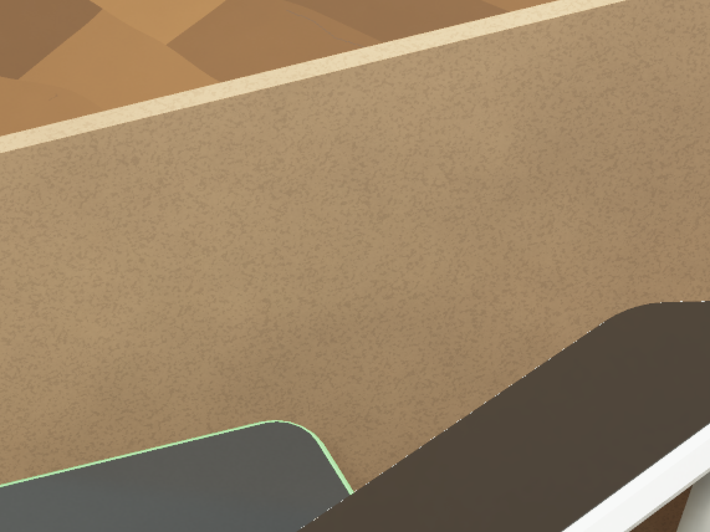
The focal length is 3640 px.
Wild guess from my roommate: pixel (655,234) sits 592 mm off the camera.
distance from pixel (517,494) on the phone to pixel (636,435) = 27 mm
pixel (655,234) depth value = 814 mm
